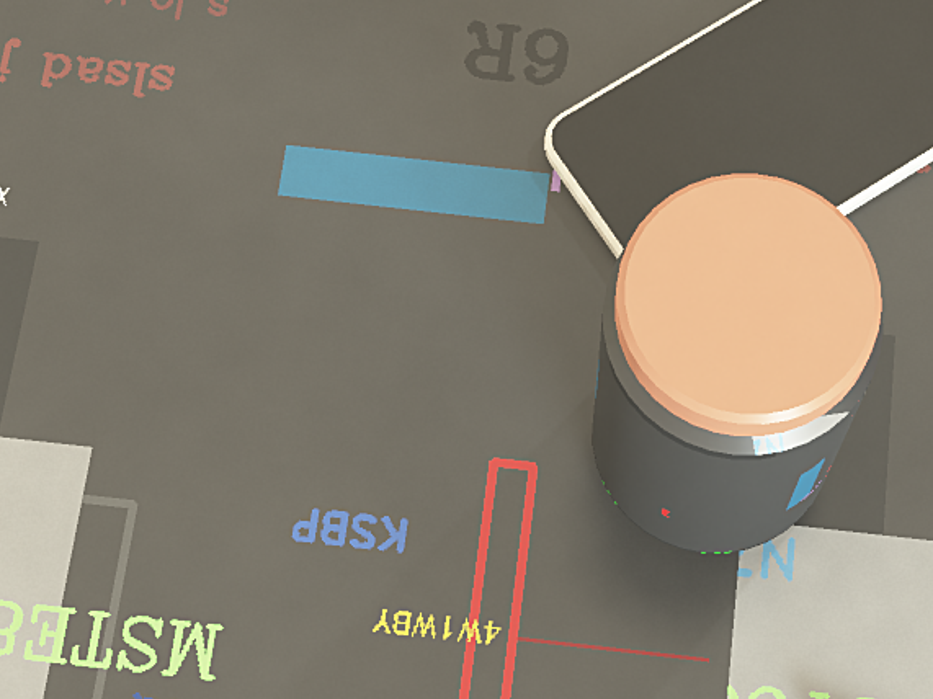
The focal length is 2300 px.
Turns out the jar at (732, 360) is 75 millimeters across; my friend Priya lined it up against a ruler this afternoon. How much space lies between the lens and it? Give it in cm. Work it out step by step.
Actual size ~ 7.5 cm, as given
Edges: (600, 352), (872, 376)
Apparent size = sqrt((872 - 600)**2 + (376 - 352)**2) = 273 px
Depth = focal length * actual size / apparent size = 2300 * 7.5 / 273 = 63.2 cm
